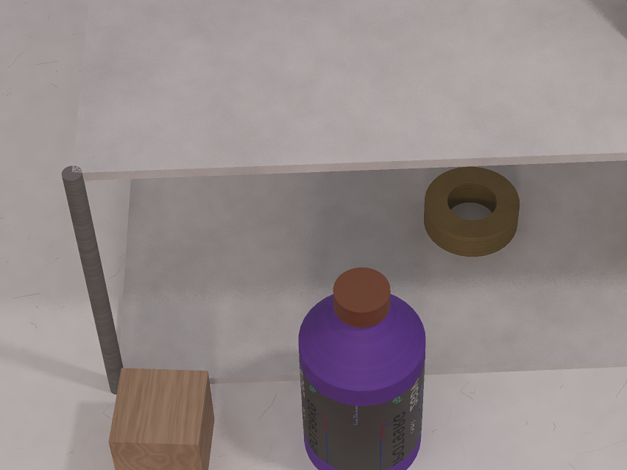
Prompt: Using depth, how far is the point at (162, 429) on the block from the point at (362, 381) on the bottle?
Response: 0.123 meters.

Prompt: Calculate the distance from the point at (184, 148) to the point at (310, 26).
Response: 0.112 meters.

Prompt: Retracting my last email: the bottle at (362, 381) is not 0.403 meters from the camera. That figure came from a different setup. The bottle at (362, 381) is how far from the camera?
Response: 0.806 meters.

